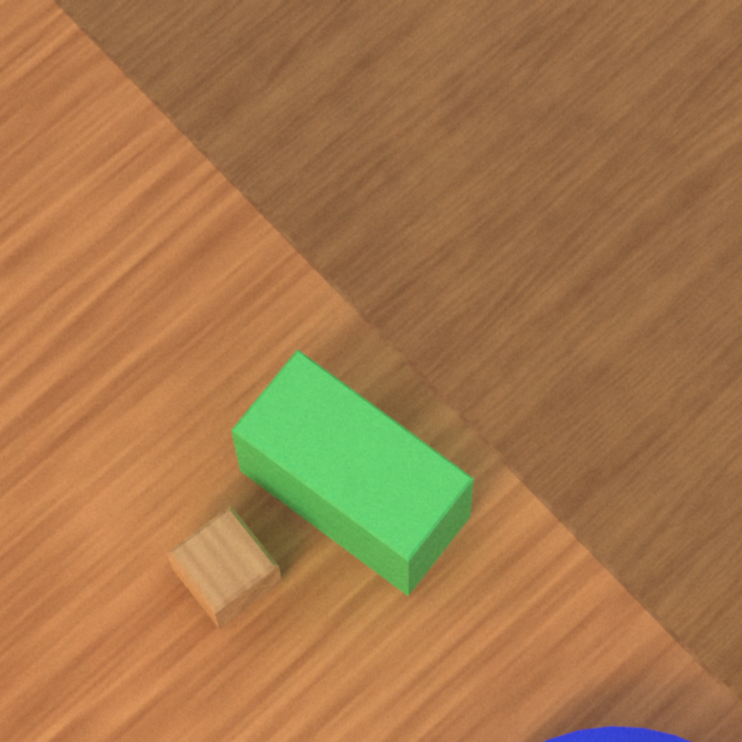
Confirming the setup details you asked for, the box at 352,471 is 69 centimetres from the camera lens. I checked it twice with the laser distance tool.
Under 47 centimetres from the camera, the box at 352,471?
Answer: No
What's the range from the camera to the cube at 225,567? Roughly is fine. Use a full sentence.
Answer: In camera coordinates, the cube at 225,567 has a depth of 70 centimetres.
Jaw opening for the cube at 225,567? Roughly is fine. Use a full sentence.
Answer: The true width of the cube at 225,567 is 2 centimetres.
